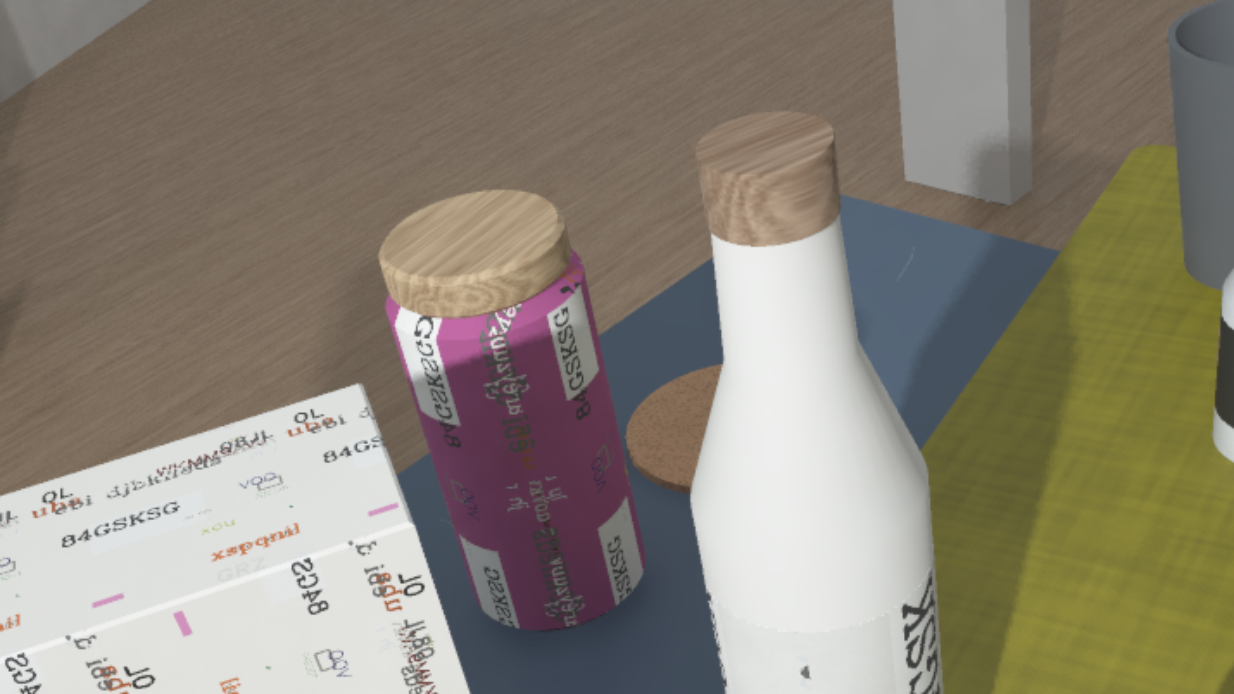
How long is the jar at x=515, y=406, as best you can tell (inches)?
6.1 inches.
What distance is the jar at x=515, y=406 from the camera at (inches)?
19.9 inches.
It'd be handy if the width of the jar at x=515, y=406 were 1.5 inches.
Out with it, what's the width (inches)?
2.5 inches.
